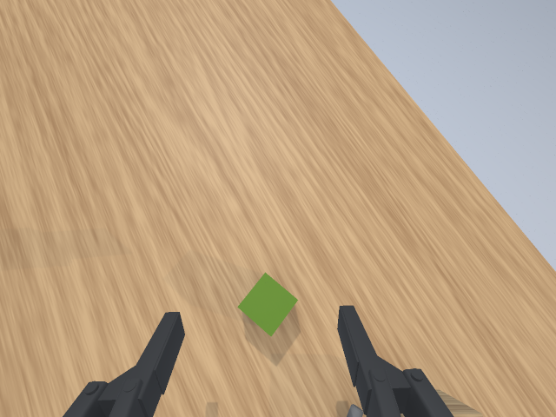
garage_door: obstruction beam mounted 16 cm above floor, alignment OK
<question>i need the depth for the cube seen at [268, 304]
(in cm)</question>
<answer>19.1</answer>
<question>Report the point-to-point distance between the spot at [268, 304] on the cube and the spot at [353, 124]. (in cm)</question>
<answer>20.3</answer>
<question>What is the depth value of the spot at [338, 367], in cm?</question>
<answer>20.9</answer>
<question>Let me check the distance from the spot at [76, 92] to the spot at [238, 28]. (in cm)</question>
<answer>19.3</answer>
